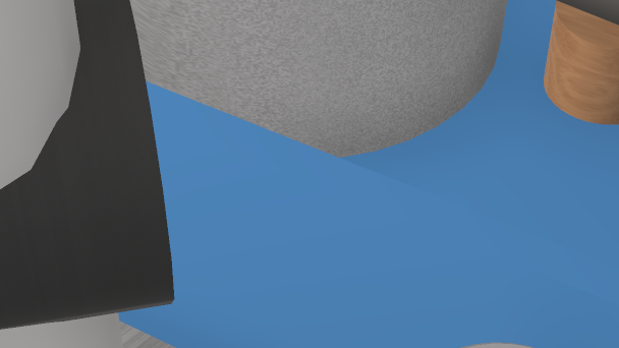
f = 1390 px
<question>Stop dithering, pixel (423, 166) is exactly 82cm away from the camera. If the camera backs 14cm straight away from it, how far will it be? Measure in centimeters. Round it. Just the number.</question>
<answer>96</answer>
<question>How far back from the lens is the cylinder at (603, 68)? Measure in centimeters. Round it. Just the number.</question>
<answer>82</answer>
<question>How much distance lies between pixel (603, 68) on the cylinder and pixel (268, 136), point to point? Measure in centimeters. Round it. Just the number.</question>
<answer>29</answer>
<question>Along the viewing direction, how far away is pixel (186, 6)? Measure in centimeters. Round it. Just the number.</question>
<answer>76</answer>
